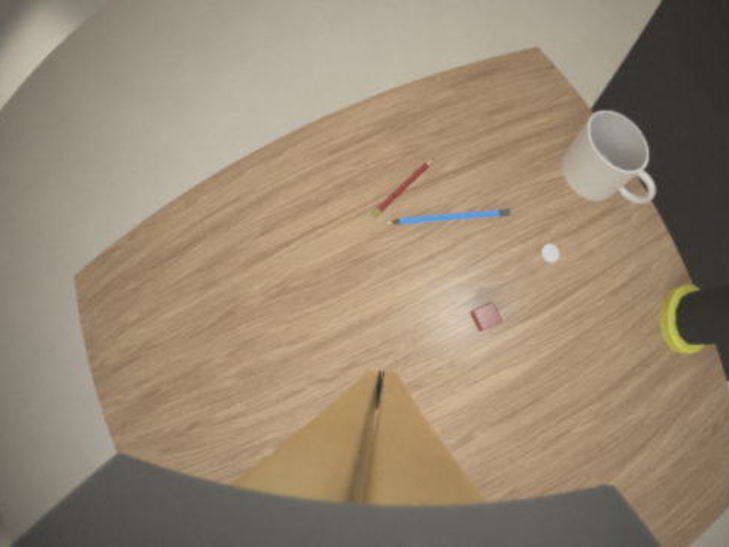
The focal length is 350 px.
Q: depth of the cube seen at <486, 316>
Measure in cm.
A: 33.8
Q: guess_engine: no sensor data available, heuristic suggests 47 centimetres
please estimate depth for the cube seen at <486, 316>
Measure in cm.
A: 33.8
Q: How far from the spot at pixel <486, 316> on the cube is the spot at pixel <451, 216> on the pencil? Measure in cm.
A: 12
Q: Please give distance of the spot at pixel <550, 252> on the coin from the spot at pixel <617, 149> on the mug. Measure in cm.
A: 17.5
